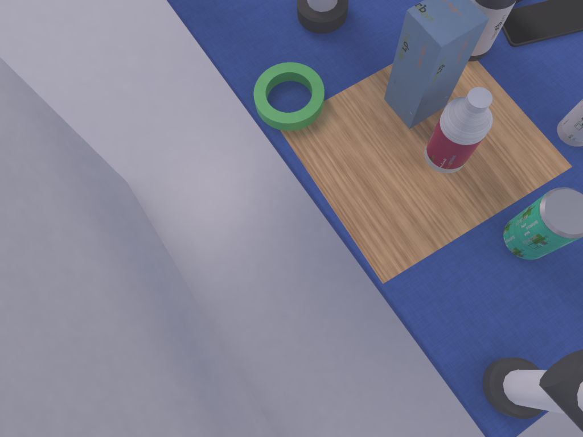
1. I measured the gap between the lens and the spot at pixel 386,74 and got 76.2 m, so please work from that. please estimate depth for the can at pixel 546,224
Estimated at 54.8 centimetres.
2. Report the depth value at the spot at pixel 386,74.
About 76.2 centimetres, going by the photo. Is 76.2 m a typo?
